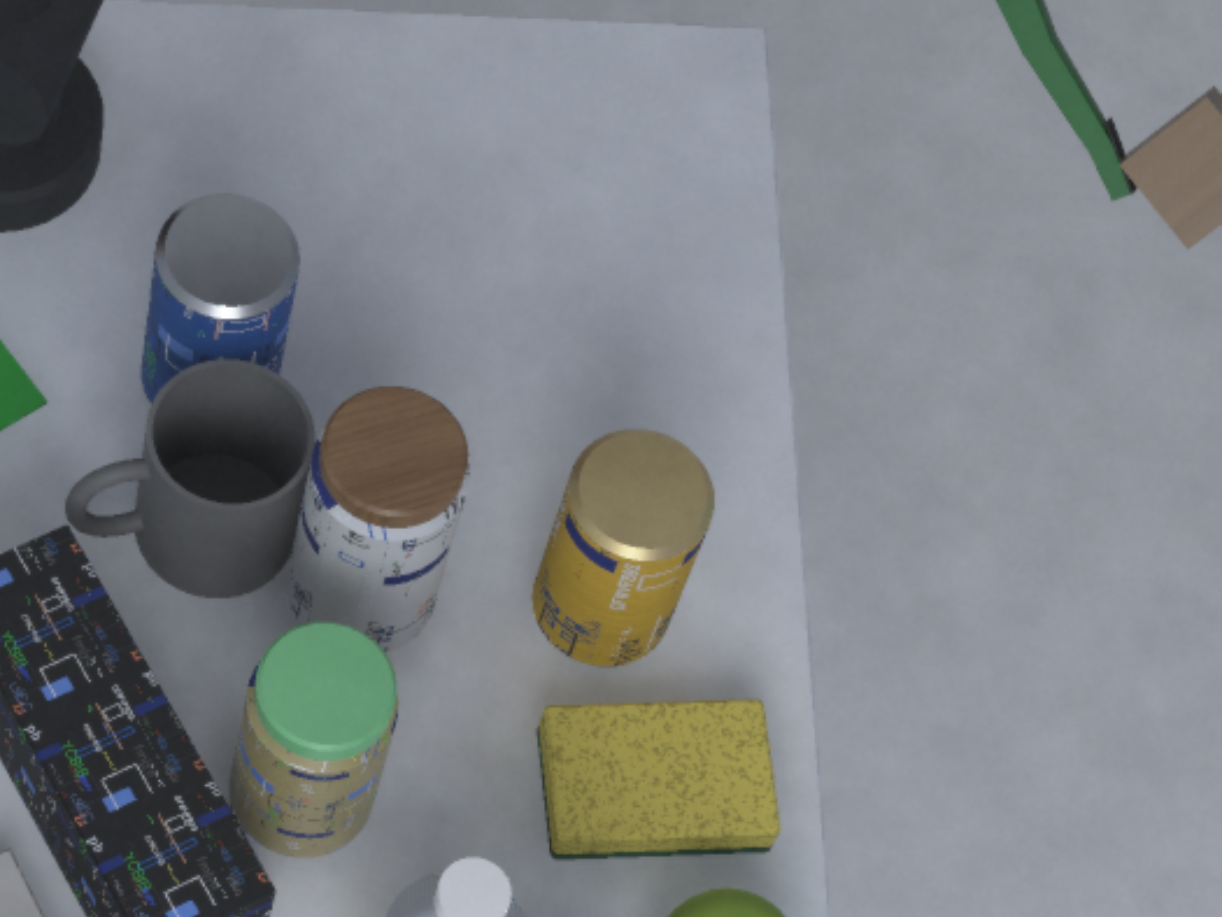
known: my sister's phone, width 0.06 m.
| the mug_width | 0.08 m. |
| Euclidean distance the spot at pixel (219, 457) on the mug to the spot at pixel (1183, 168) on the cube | 0.49 m. |
